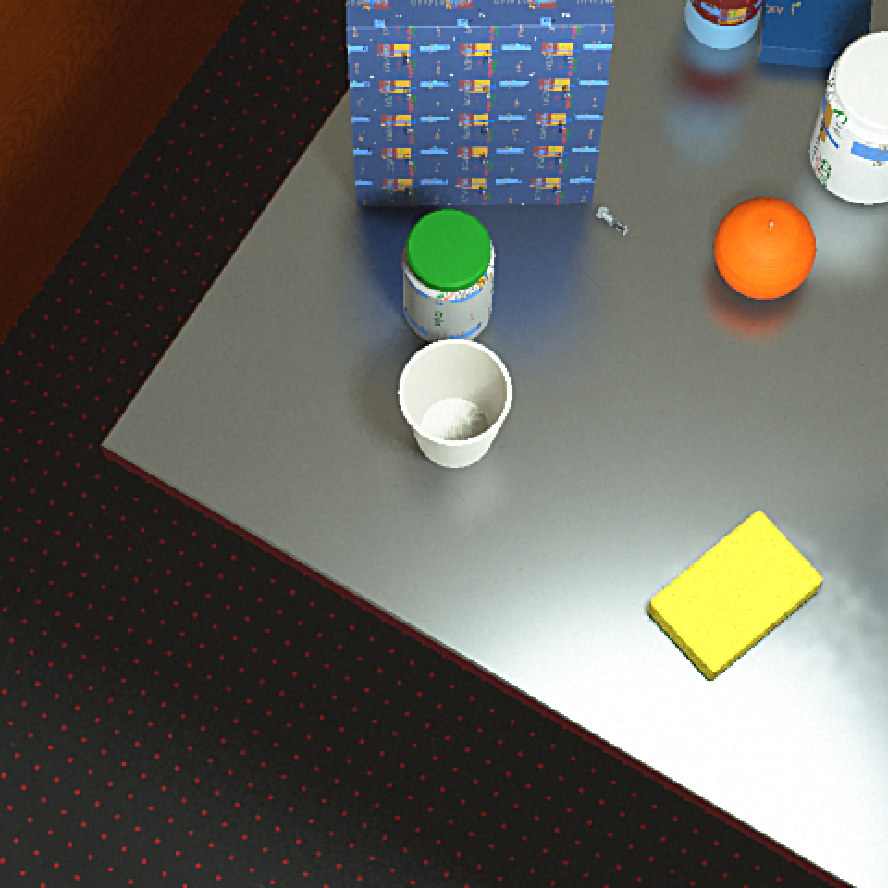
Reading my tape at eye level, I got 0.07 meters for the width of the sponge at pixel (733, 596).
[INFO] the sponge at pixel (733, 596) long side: 0.11 meters.
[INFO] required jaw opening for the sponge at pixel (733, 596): 0.07 meters.
